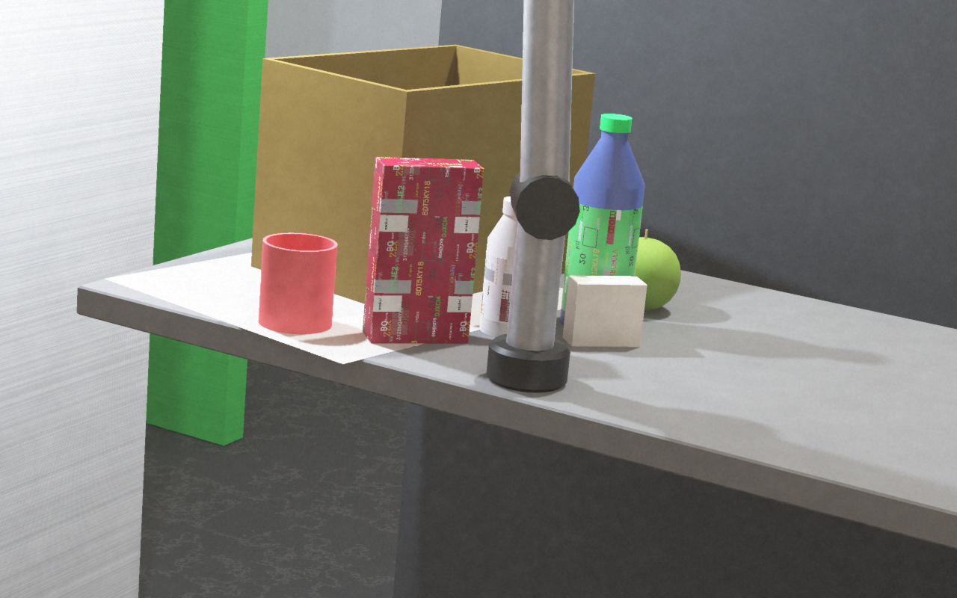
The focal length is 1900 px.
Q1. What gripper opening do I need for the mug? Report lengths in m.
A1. roughly 0.07 m

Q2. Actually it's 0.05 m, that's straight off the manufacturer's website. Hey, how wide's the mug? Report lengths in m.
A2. 0.05 m

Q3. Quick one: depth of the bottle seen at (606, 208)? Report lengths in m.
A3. roughly 1.33 m

